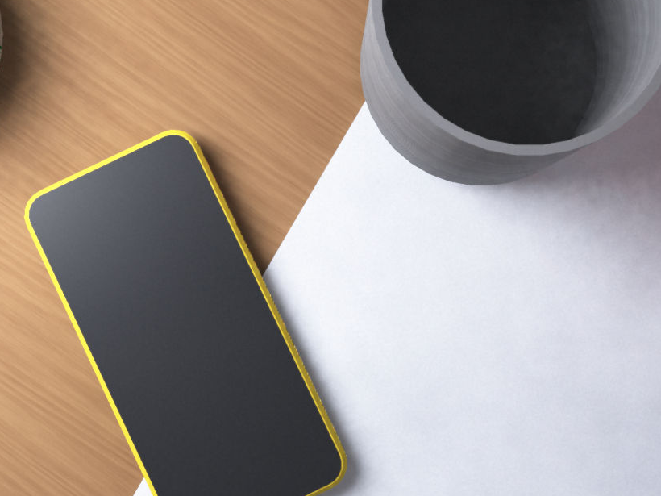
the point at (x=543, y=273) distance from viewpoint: 34.6 centimetres
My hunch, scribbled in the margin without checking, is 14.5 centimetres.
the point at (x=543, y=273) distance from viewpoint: 34.6 centimetres
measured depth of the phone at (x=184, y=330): 33.6 centimetres
